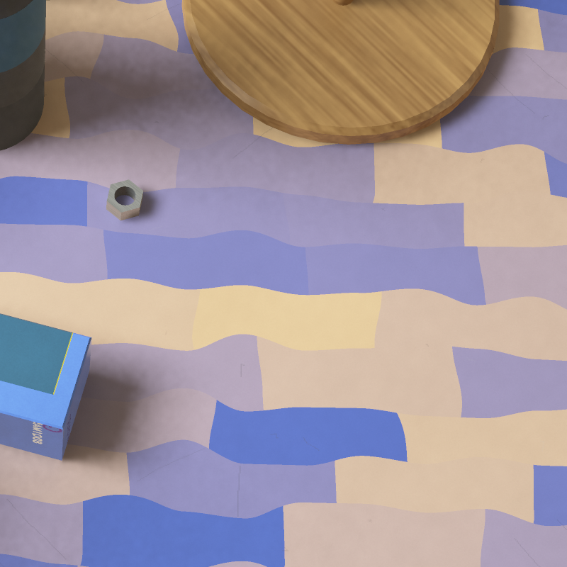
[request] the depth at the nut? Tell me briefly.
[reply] 1077 millimeters or so.
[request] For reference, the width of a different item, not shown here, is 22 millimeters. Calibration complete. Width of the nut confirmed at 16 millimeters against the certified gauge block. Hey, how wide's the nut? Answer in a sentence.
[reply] It's 16 millimeters, as stated.
